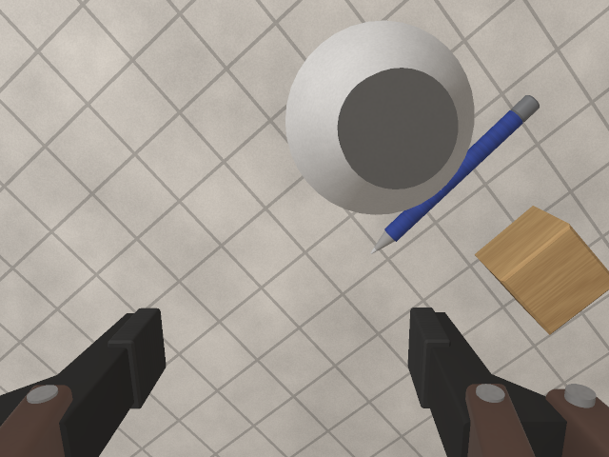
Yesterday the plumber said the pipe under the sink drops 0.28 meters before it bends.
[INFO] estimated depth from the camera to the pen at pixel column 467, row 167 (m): 0.232
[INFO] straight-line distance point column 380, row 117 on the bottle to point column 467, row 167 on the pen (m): 0.135
